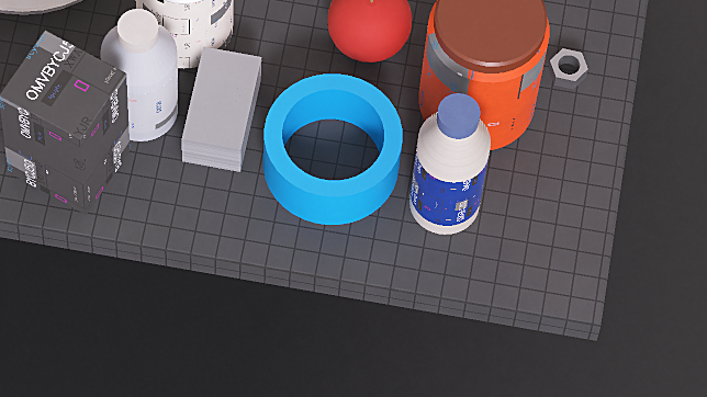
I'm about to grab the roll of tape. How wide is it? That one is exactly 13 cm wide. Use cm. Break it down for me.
True span = 13.0 cm (given)
No estimate is needed, so the answer is 13.0 cm.
